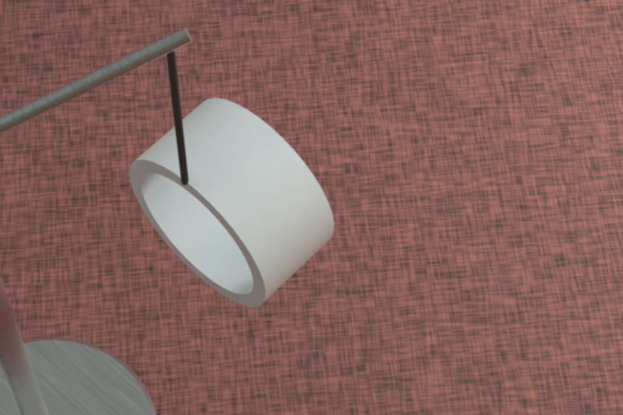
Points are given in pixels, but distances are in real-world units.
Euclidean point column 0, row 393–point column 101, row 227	131 mm
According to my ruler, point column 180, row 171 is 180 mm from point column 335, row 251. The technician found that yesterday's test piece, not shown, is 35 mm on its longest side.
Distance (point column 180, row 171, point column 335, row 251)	180 mm
